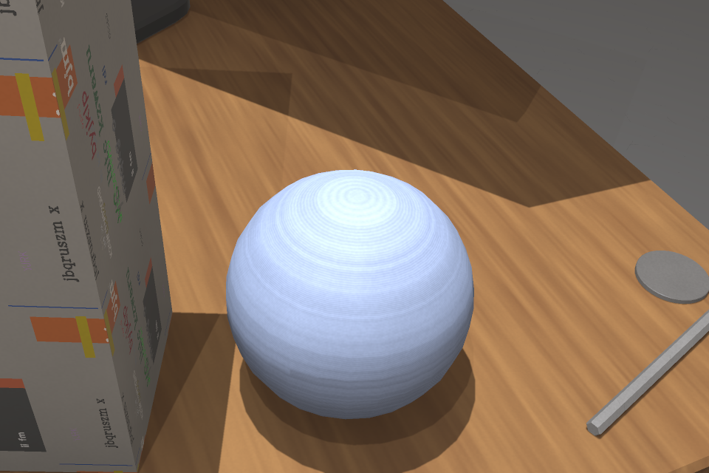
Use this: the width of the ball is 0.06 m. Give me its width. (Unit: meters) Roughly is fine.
0.06 m
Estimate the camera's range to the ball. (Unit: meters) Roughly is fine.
approx. 0.17 m
